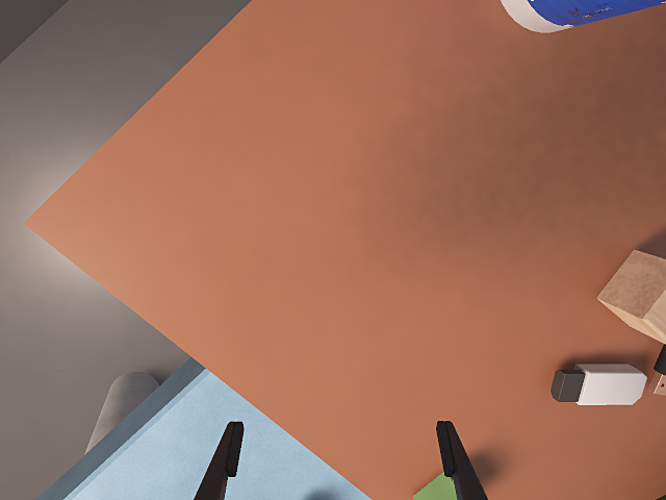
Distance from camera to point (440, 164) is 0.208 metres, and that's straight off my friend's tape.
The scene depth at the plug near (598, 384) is 0.249 metres.
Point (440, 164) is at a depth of 0.208 metres.
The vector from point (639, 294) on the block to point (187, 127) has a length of 0.215 metres.
